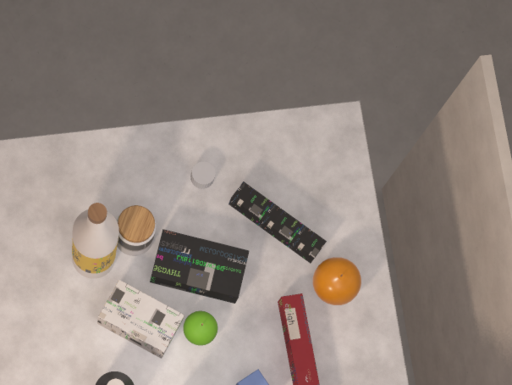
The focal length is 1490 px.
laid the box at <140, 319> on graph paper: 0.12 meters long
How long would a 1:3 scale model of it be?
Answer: 0.04 meters
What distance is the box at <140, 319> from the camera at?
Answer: 2.4 meters
